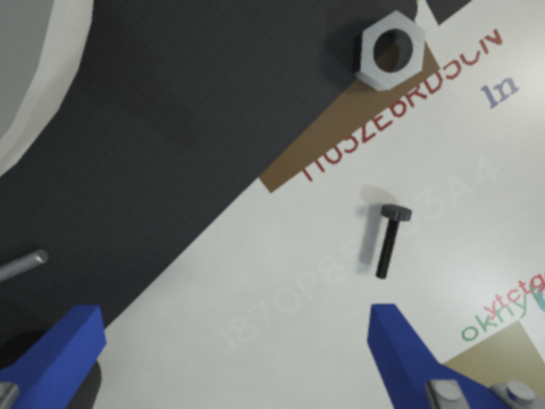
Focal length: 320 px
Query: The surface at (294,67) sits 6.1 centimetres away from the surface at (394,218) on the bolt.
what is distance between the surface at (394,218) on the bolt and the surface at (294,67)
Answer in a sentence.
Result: The straight-line distance between the surface at (394,218) on the bolt and the surface at (294,67) is 6.1 centimetres.
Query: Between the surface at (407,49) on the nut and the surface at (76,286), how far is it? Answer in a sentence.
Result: In the real scene, the surface at (407,49) on the nut and the surface at (76,286) are separated by 14.5 centimetres, point to point.
